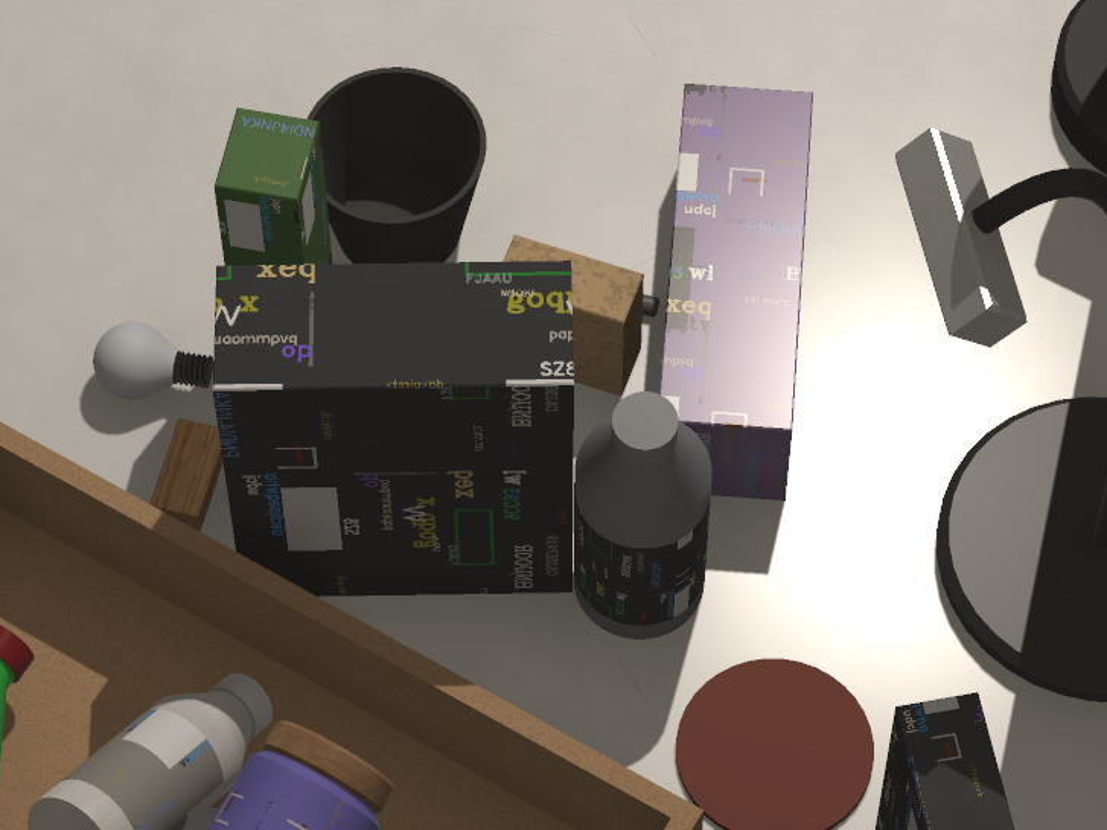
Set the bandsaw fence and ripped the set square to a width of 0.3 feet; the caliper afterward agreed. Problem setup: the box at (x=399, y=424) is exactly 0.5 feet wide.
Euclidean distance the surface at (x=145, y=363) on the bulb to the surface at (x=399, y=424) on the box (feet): 0.7
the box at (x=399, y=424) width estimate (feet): 0.5
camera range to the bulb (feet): 6.3
